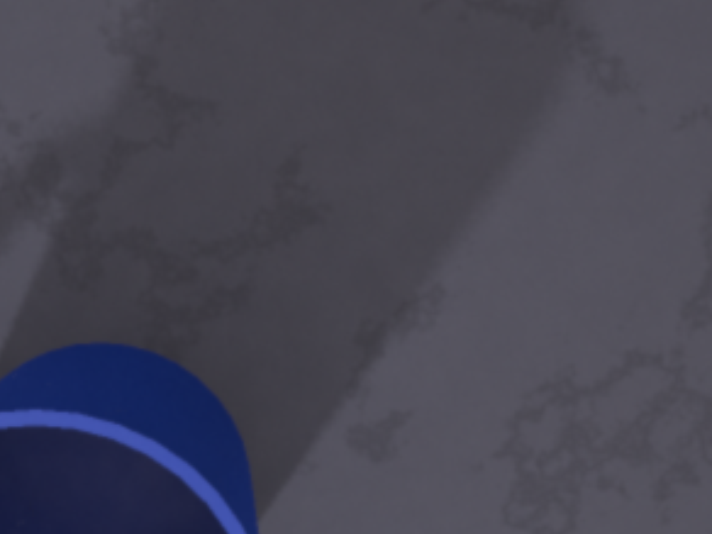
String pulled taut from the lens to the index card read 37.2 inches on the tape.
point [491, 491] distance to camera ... 11.7 inches
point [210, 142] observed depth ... 11 inches
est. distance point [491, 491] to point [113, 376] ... 5.2 inches
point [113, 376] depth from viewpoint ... 8.8 inches
